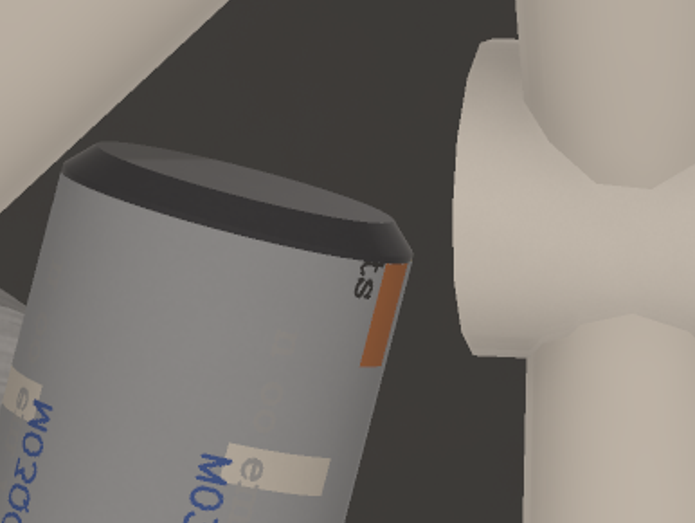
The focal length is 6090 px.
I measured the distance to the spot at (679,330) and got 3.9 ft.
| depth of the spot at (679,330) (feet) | 3.9 |
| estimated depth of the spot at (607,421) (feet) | 3.9 |
